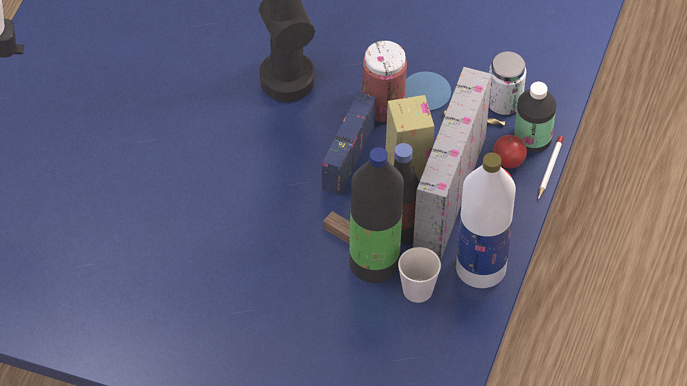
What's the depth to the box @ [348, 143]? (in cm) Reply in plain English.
Along the camera's viewing axis, the box @ [348, 143] is 428 centimeters out.
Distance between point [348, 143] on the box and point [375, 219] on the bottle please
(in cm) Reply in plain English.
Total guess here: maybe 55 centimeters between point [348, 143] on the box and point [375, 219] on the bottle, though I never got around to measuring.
In the real scene, point [348, 143] on the box and point [375, 219] on the bottle are separated by 27 centimeters, point to point.
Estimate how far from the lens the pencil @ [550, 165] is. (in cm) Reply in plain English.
In camera coordinates, the pencil @ [550, 165] has a depth of 435 centimeters.
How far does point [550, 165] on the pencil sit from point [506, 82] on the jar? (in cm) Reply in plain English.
Going straight from point [506, 82] on the jar to point [550, 165] on the pencil covers 17 centimeters.
